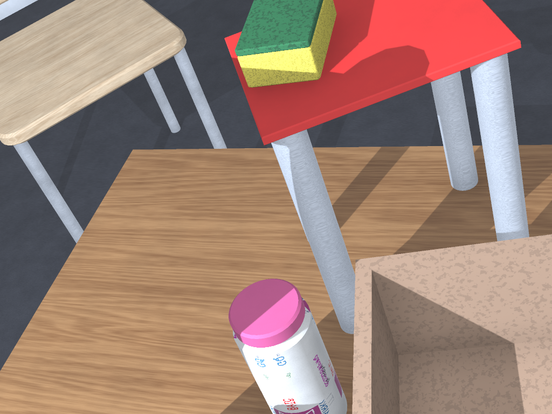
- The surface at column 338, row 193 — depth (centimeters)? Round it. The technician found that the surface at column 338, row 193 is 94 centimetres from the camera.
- The camera is 94 centimetres from the surface at column 338, row 193.
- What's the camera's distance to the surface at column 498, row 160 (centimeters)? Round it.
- 70 centimetres.
